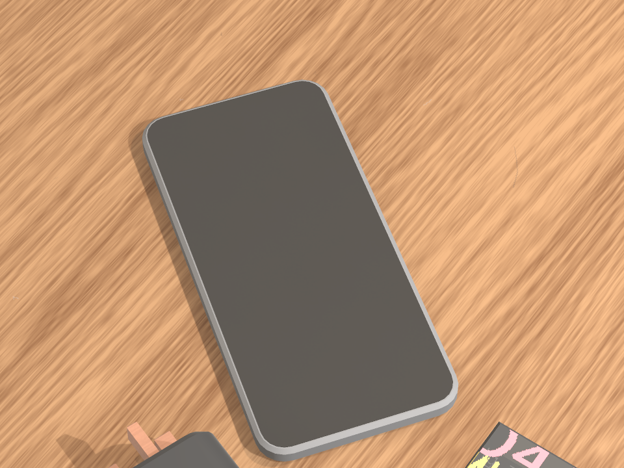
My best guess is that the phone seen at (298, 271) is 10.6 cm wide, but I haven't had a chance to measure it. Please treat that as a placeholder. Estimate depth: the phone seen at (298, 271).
Approx. 75.6 cm.
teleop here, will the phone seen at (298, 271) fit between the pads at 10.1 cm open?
Yes.
